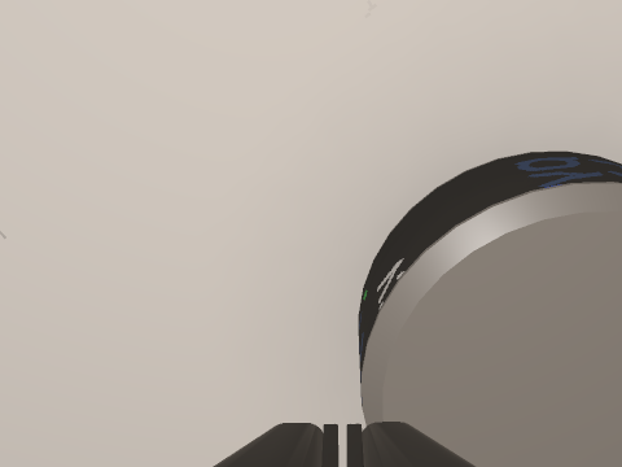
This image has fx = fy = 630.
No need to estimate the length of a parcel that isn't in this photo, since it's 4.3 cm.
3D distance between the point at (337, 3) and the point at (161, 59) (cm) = 3.9
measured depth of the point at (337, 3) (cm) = 13.1
